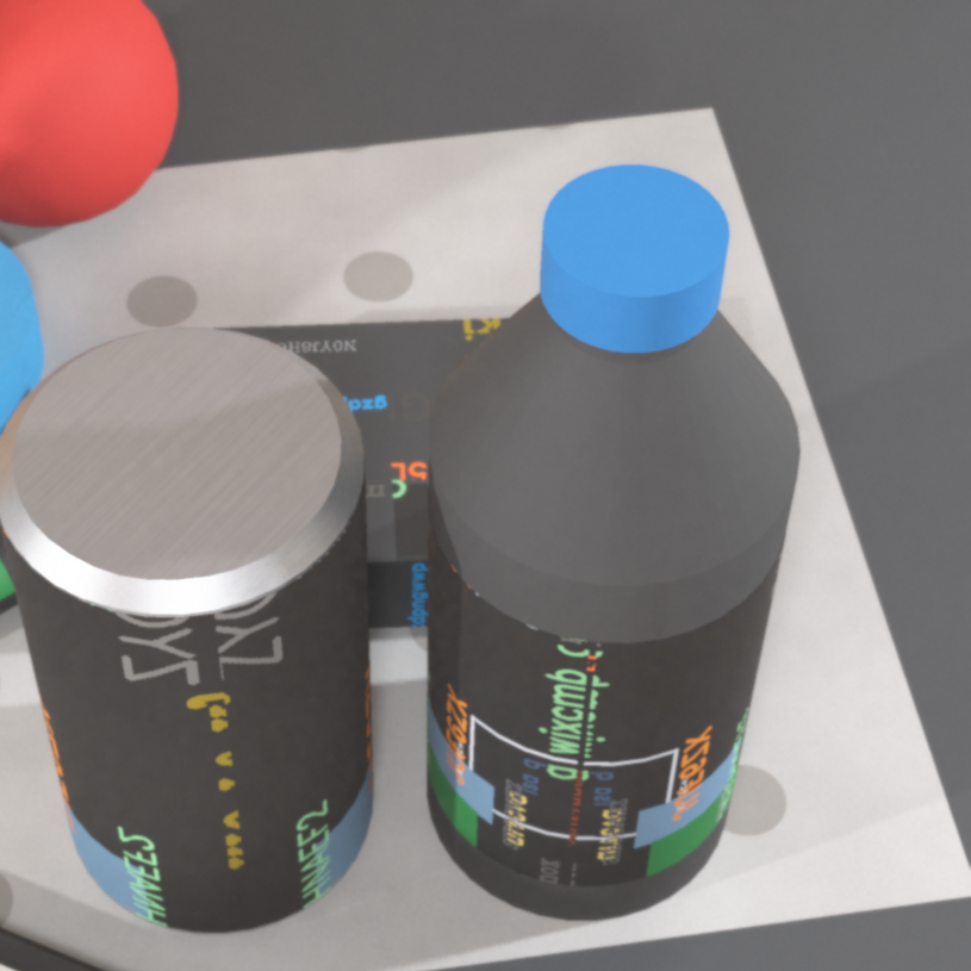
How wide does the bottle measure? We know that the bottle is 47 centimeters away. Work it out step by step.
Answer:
Distance from the camera = 47.0 cm (your figure)
Endpoints: (428, 539), (783, 545)
Span in pixels = sqrt((783 - 428)^2 + (545 - 539)^2) = 355 px
Focal length: about 2350 px
True span = distance from the camera * span in pixels / focal length = 47.0 * 355 / 2350 = 7.1 cm
